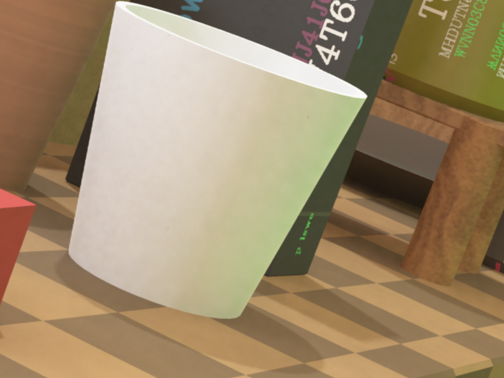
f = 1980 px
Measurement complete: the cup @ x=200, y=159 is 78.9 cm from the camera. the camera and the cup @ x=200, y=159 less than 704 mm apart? No
